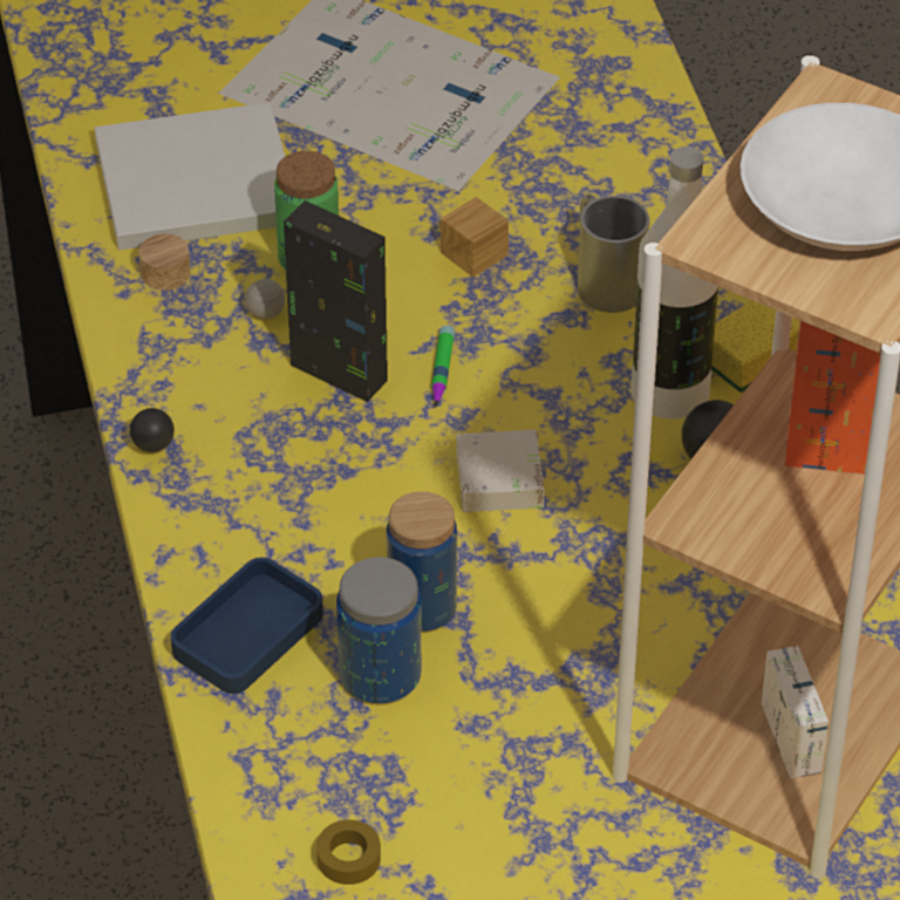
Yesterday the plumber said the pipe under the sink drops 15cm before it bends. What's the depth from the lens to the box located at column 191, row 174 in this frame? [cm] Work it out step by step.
Real size ≈ 17.8 cm
Edges: (105, 188), (277, 163)
Size in the image = √((277 − 105)² + (188 − 163)²) = 174 px
Focal length ≈ 3250 px
Depth = focal length × real size / size in the image = 3250 × 17.8 / 174 = 332.5 cm
